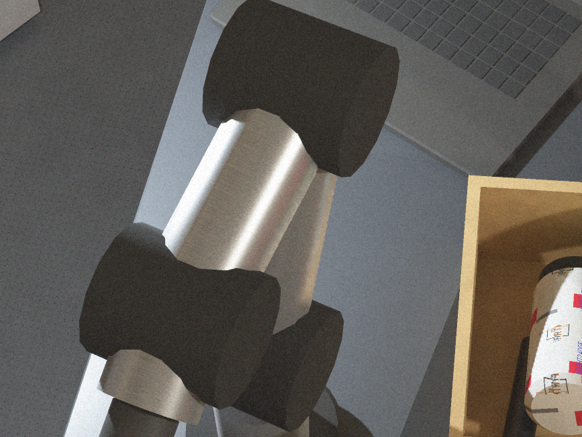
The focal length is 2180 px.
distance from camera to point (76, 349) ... 2.81 meters.
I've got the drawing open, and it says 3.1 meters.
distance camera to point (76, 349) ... 3.1 meters.
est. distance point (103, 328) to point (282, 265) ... 0.18 meters.
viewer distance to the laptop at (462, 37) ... 2.3 meters.
